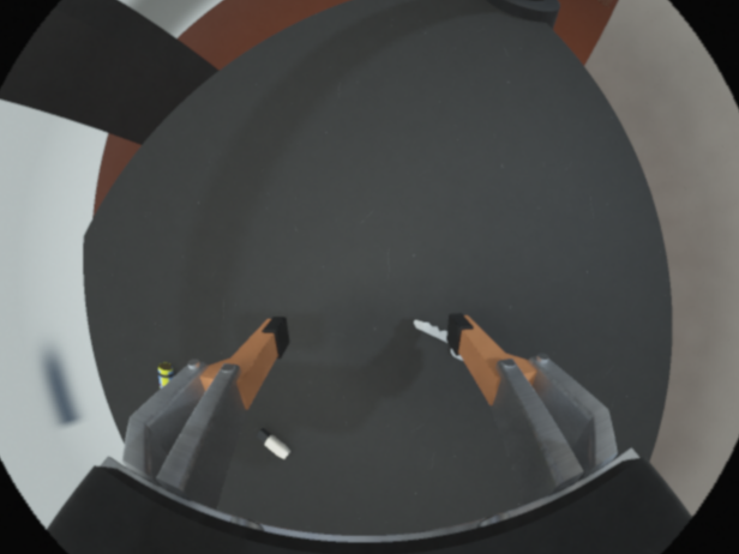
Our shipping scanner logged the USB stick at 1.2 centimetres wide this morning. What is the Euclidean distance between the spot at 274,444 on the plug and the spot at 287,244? Measured point to point, the spot at 274,444 on the plug and the spot at 287,244 are 18.4 centimetres apart.
